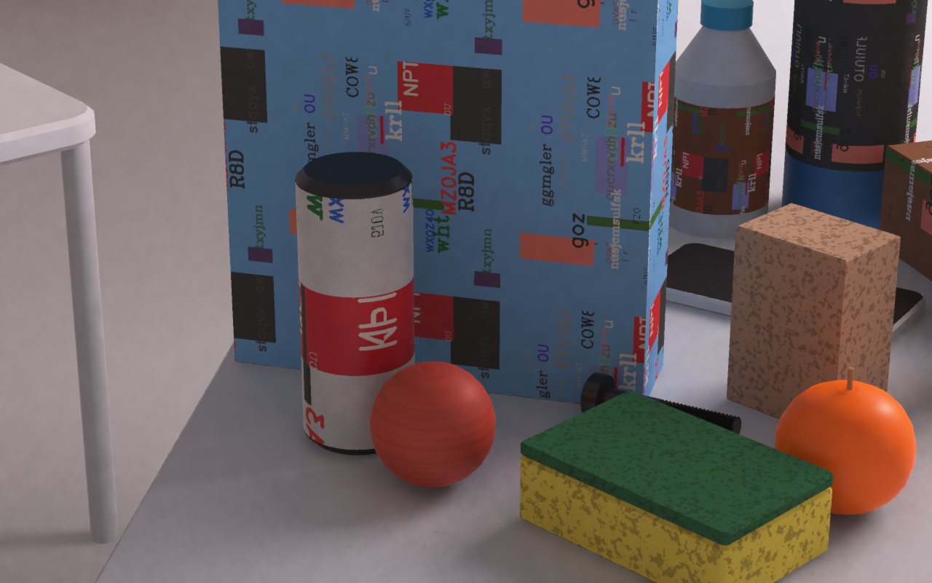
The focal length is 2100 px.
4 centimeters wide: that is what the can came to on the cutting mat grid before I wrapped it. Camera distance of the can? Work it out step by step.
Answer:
True span ≈ 4.0 cm (as stated)
Endpoints: (299, 304), (413, 302)
Span in the image = sqrt((413 - 299)^2 + (304 - 302)^2) = 114 px
Distance = focal length * true span / span in the image = 2100 * 4.0 / 114 = 73.7 cm
